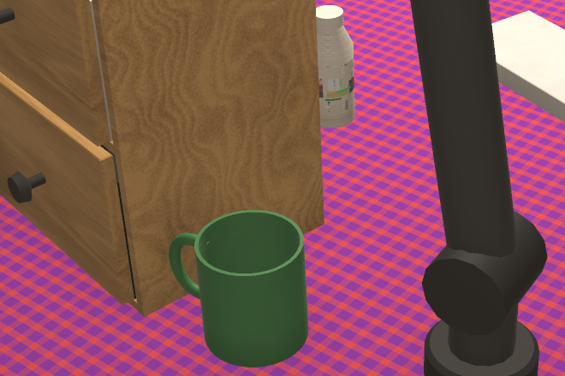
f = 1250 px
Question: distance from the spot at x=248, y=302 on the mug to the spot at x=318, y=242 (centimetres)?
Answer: Roughly 18.2 centimetres in a straight line.

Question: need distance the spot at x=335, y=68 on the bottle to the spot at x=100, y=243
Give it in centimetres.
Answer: 33.5 centimetres or so.

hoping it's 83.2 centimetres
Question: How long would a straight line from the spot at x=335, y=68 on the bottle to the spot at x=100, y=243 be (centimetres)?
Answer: roughly 33.5 centimetres

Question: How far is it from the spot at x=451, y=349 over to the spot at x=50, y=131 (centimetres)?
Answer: About 36.7 centimetres.

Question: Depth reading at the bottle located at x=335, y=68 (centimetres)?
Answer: Around 124.4 centimetres.

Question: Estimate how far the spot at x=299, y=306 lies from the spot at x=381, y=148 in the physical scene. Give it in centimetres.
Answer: approx 30.6 centimetres

